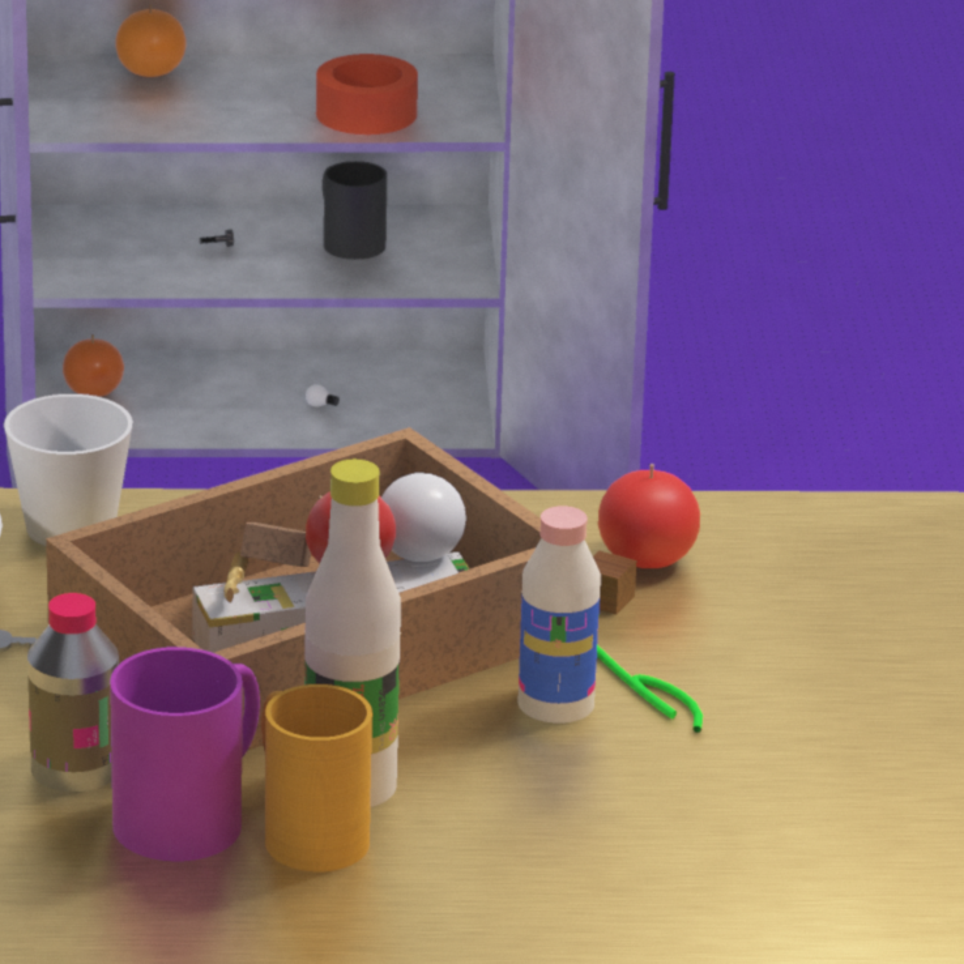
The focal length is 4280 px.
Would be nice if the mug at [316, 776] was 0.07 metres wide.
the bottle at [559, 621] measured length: 0.15 metres.
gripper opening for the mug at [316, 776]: 0.06 metres.
